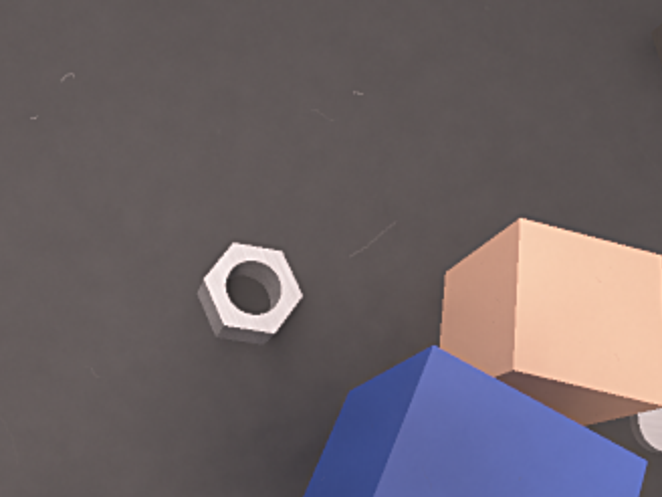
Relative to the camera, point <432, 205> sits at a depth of 25.7 centimeters.
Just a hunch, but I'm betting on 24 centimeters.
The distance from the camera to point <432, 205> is 25.7 centimeters.
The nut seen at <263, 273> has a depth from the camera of 22 centimeters.
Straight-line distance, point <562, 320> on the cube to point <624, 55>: 15.4 centimeters.
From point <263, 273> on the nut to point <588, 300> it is 9 centimeters.
